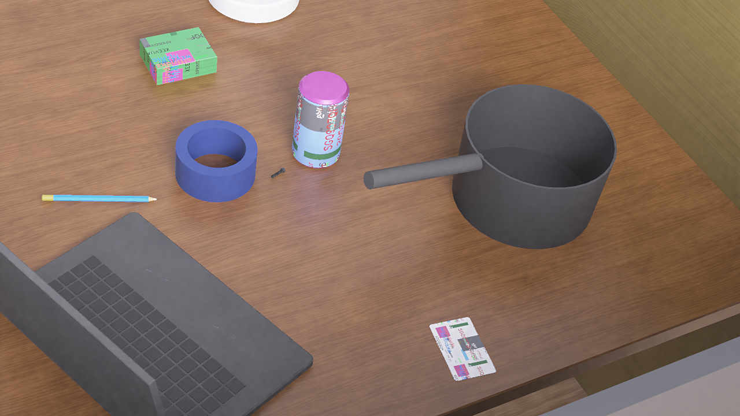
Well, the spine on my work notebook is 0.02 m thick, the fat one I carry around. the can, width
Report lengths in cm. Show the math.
Depth ≈ 158.3 cm
Edges: (295, 116), (344, 123)
Apparent span = √((344 − 295)² + (123 − 116)²) = 49 px
Focal length ≈ 1210 px
Actual span = depth × apparent span / focal length = 158.3 × 49 / 1210 = 6.4 cm
